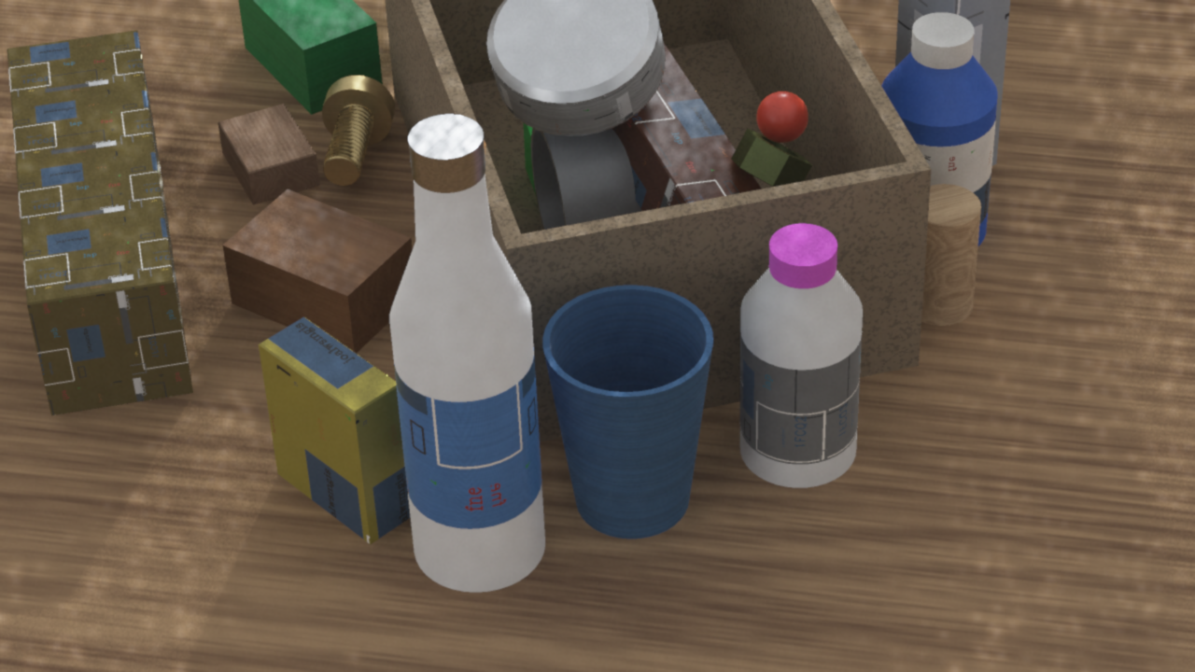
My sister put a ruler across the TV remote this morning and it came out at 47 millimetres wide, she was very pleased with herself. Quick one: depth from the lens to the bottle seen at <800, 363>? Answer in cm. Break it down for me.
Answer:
True span ~ 5.4 cm
Edge pixels: (740, 356), (860, 356)
Apparent span = 860 - 740 = 120 px
Focal length ~ 2670 px
Depth = focal length * true span / apparent span = 2670 * 5.4 / 120 = 120.2 cm
